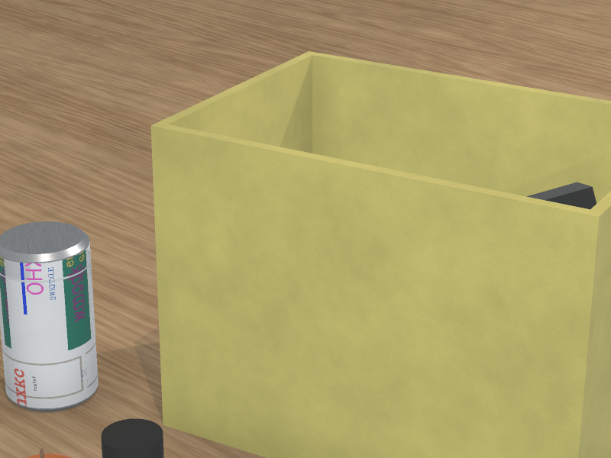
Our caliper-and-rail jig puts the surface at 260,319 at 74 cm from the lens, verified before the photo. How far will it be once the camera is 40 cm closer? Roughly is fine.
That comes to 34 cm.

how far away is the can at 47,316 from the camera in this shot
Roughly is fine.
The depth is 79 cm.

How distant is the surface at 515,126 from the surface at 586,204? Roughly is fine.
It comes to 8 cm.

